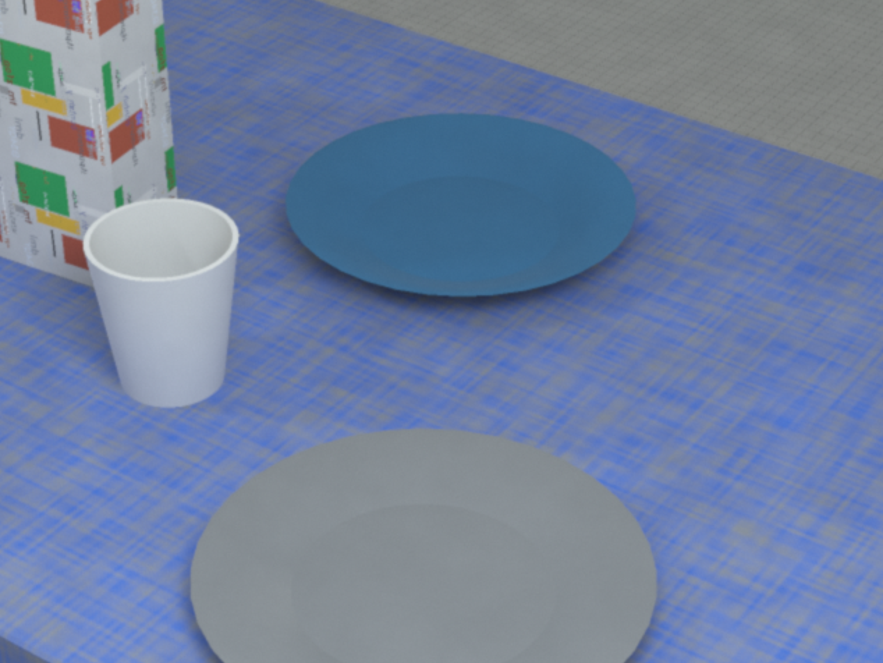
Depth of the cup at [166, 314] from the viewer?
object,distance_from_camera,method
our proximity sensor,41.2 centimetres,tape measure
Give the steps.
Physical span ~ 6.7 cm
Edge pixels: (99, 302), (230, 302)
Span in the image = 230 - 99 = 131 px
Focal length ~ 2120 px
Distance = focal length * physical span / span in the image = 2120 * 6.7 / 131 = 108.4 cm
